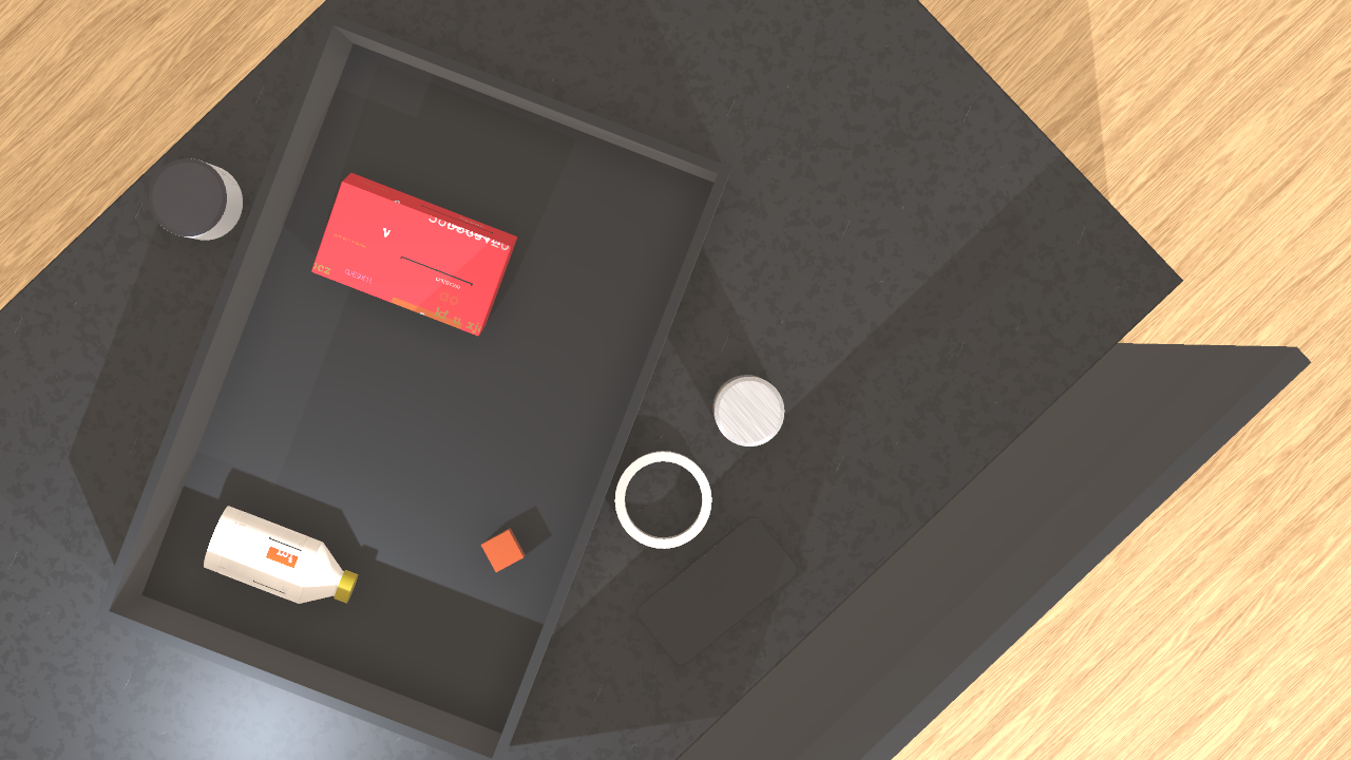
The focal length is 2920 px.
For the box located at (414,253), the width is 0.1m.
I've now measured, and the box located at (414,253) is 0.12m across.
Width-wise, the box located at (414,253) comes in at 0.12m.
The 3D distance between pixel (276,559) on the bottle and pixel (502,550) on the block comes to 0.25m.
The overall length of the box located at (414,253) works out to 0.2m.
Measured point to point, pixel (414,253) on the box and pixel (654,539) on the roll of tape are 0.42m apart.
